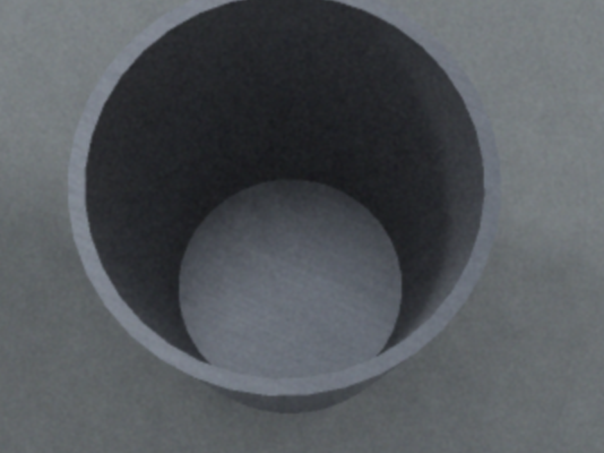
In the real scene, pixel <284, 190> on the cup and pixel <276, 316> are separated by 28 mm, point to point.
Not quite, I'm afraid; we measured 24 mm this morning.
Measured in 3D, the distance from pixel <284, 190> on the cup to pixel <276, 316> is 24 mm.
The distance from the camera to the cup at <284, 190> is 390 mm.
